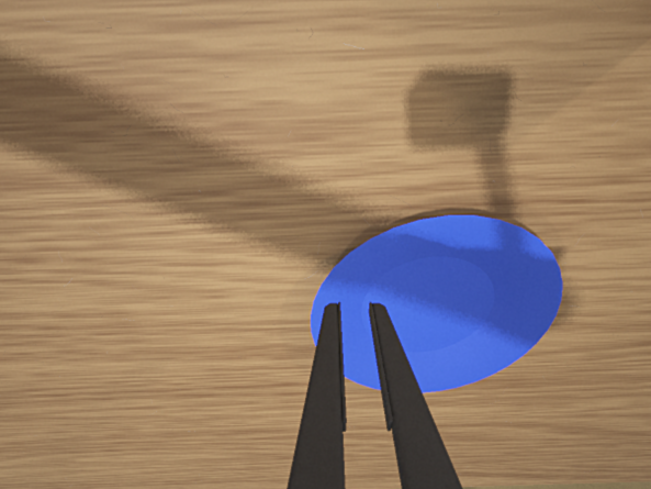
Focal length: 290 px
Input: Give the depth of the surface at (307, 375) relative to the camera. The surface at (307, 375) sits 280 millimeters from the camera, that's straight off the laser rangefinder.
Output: That's 280 millimeters.
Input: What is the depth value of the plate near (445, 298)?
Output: 221 millimeters from the camera.
